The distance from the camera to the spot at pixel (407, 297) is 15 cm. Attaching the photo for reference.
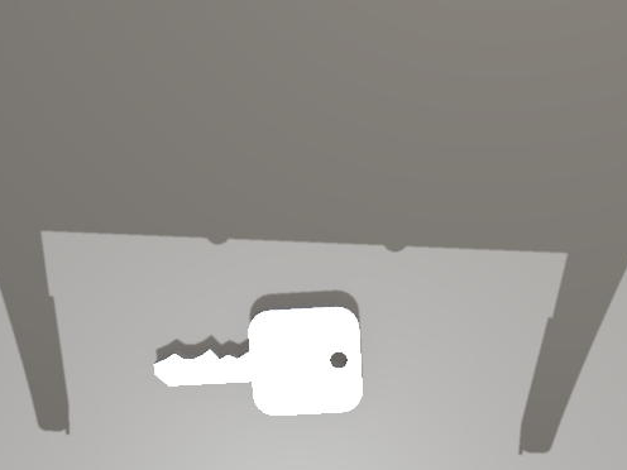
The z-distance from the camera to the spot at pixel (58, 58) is 14 cm.
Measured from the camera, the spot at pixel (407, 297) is 15 cm away.
